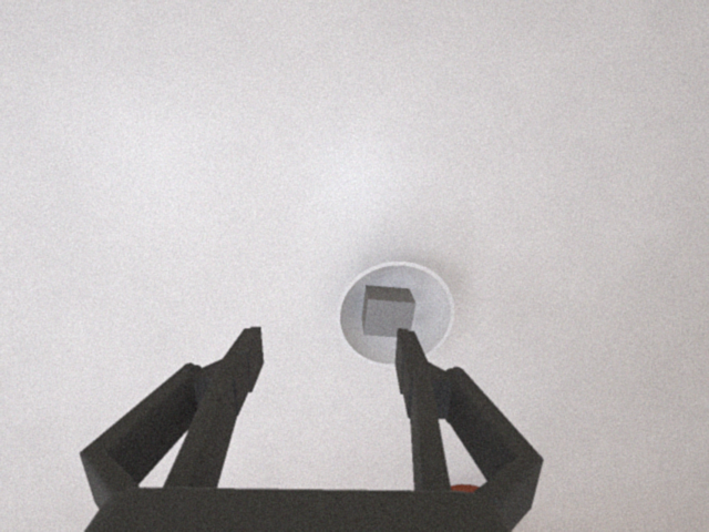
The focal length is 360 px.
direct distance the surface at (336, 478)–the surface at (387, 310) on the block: 219 millimetres.
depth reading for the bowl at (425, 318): 304 millimetres.
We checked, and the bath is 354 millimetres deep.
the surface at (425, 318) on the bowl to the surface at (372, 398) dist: 99 millimetres.
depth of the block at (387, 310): 272 millimetres.
